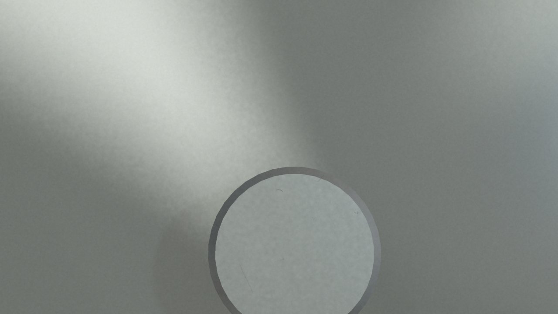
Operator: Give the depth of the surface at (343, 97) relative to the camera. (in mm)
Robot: It's 354 mm away.
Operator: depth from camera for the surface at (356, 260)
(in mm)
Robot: Estimated at 308 mm.
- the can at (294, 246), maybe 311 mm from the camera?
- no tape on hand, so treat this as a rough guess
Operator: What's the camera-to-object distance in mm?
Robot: Its depth is about 309 mm.
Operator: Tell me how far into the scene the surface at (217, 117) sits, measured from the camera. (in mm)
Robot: Somewhere near 354 mm.
